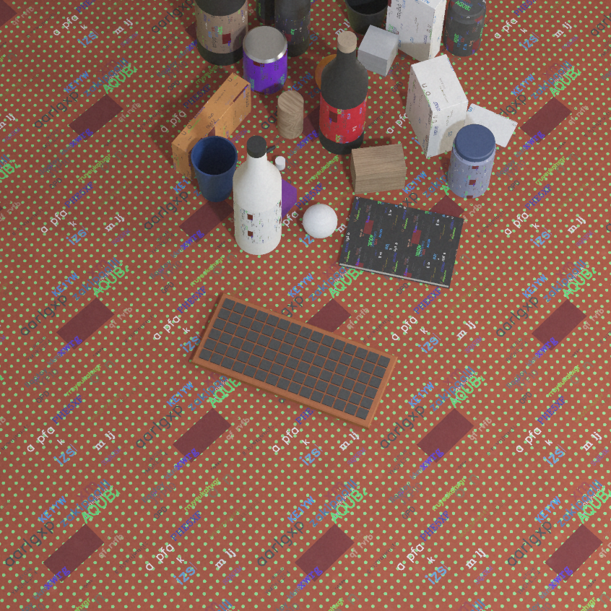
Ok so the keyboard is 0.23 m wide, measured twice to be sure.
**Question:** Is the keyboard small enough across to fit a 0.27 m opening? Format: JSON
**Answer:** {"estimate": true}

